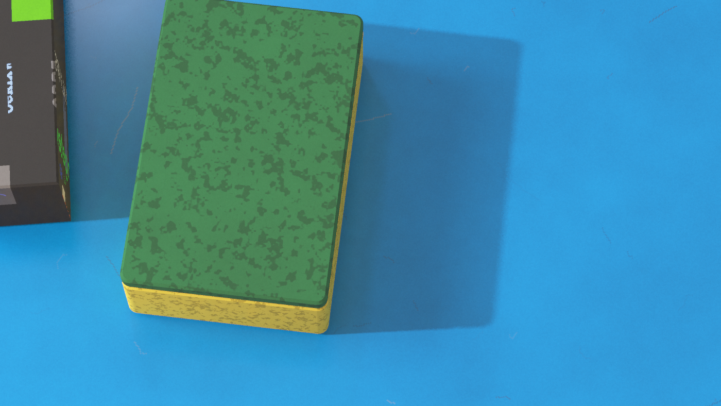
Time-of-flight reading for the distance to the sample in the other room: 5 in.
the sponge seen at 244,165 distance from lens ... 32.1 in
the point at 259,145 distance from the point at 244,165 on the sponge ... 0.4 in
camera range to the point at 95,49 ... 34.3 in
